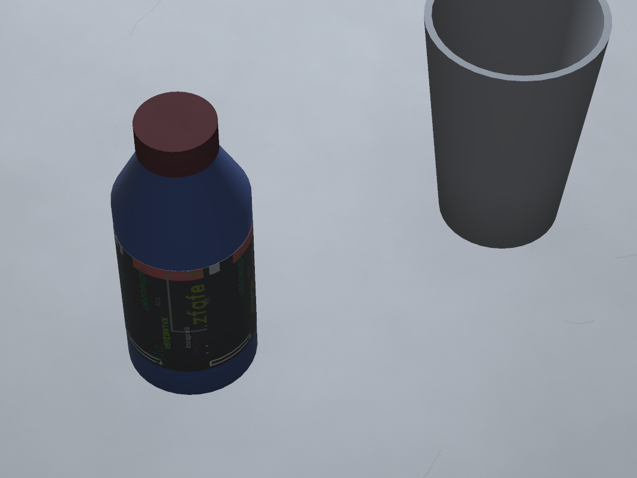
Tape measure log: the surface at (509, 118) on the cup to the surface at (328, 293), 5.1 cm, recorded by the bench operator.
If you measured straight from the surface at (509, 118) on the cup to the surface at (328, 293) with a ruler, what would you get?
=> 5.1 cm
